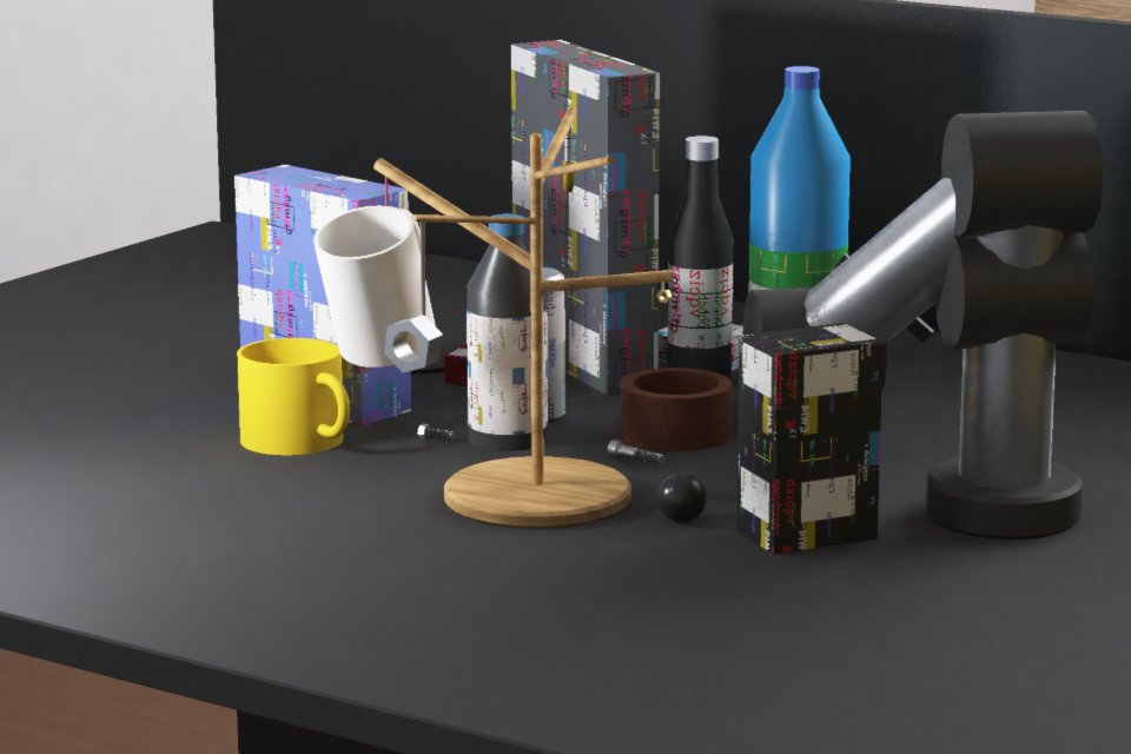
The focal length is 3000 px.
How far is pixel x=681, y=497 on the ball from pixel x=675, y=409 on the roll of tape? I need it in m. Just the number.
0.21
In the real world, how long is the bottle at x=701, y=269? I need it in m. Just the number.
0.22
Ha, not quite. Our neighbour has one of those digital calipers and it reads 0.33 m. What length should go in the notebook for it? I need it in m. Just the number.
0.33
